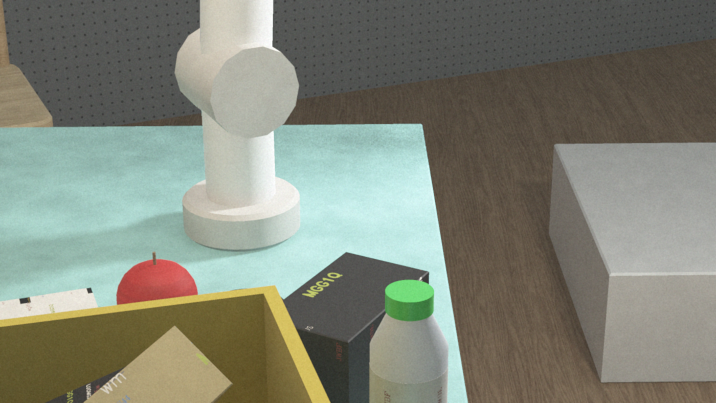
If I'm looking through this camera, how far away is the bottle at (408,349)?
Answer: 78.2 centimeters
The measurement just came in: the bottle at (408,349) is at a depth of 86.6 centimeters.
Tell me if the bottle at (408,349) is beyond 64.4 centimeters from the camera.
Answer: yes
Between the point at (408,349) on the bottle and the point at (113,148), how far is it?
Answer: 74.5 centimeters
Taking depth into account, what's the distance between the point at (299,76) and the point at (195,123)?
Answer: 41.7 centimeters
